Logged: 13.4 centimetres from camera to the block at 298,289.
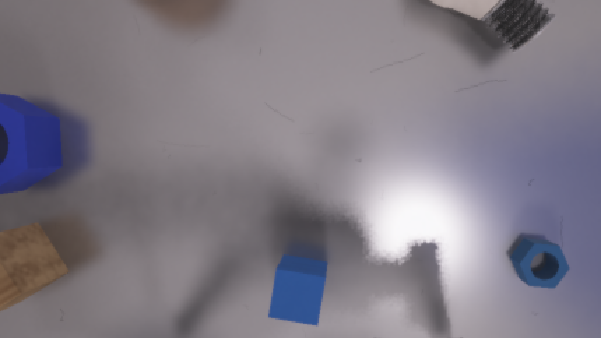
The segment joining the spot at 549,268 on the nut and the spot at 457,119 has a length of 6.7 centimetres.
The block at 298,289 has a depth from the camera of 13.4 centimetres.
